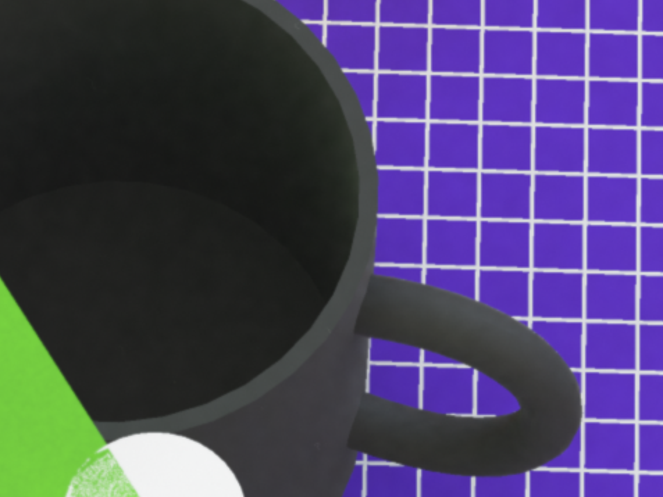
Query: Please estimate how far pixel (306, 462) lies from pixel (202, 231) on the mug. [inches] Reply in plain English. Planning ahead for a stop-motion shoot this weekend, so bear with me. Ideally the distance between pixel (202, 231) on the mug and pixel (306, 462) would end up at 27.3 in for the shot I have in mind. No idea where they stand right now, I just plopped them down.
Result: Somewhere around 2.8 in.
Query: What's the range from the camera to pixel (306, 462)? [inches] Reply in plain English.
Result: I'd estimate 34.5 in.
